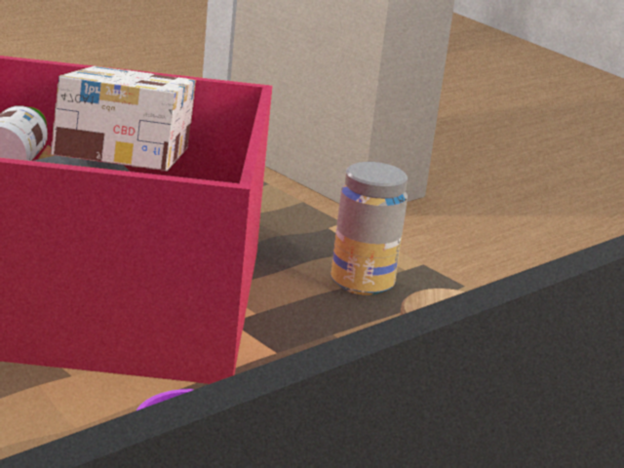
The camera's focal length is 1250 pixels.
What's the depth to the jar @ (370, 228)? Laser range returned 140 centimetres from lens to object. 140 centimetres.
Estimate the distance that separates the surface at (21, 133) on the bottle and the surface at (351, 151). 246.1 centimetres.
